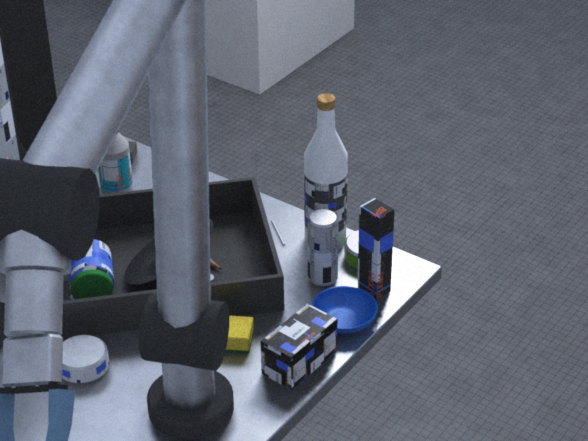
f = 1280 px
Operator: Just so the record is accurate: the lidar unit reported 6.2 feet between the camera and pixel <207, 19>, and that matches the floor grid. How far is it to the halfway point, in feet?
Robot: 3.1 feet
